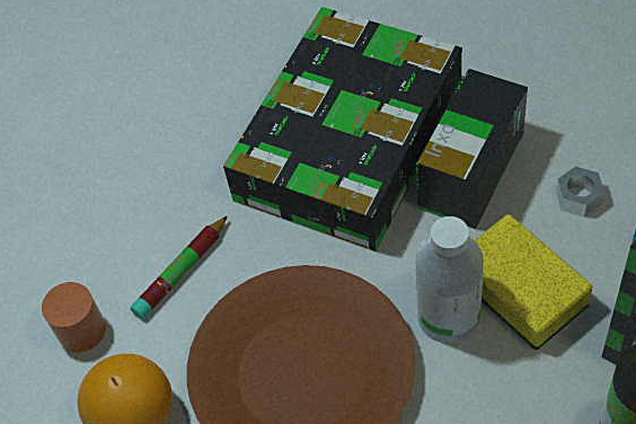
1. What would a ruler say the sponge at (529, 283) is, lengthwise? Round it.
11 centimeters
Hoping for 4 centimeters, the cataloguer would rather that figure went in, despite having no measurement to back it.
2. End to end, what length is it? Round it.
11 centimeters
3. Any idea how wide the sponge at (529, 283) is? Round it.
7 centimeters
